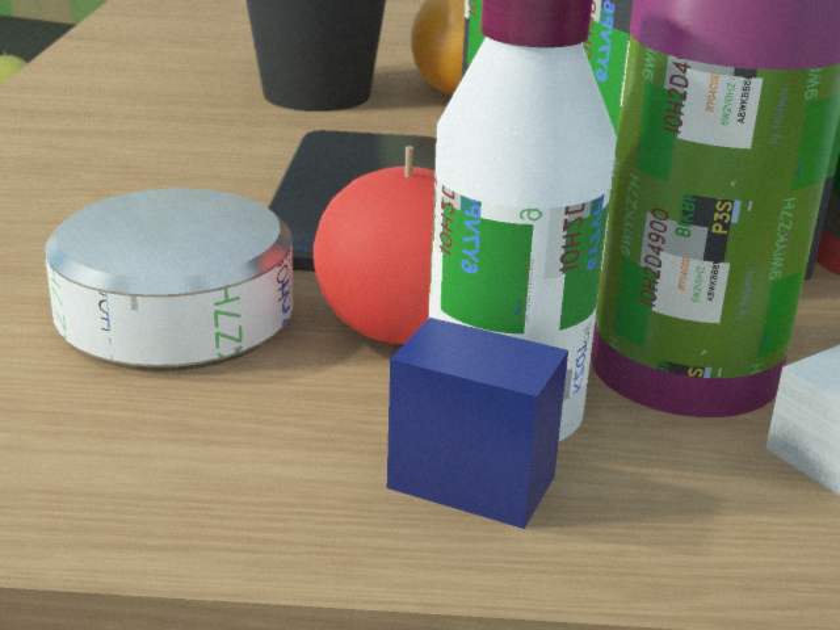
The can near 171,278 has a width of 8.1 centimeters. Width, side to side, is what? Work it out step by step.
Physical span = 8.1 cm (given)
Answer: 8.1 cm
